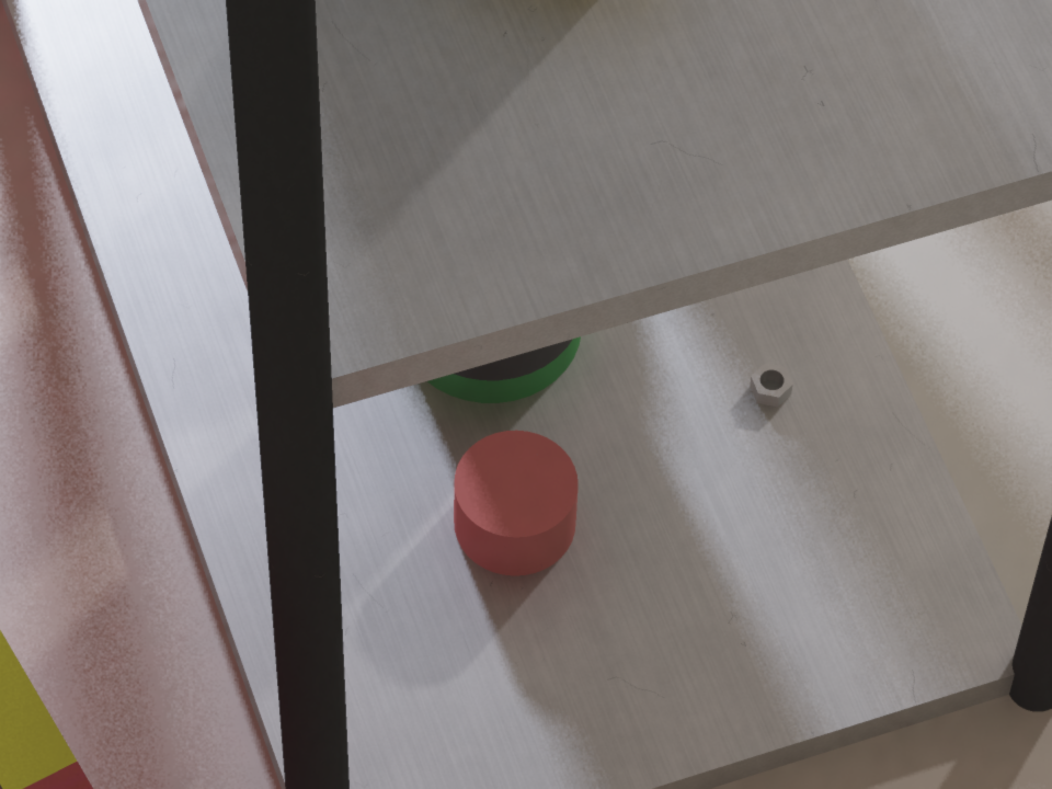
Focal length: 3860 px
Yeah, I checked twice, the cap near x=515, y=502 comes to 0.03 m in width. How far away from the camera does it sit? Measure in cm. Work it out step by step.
Actual size ≈ 3.0 cm (given)
Edges: (454, 503), (576, 503)
Size in the image = 576 - 454 = 122 px
Depth = focal length × actual size / size in the image = 3860 × 3.0 / 122 = 94.9 cm
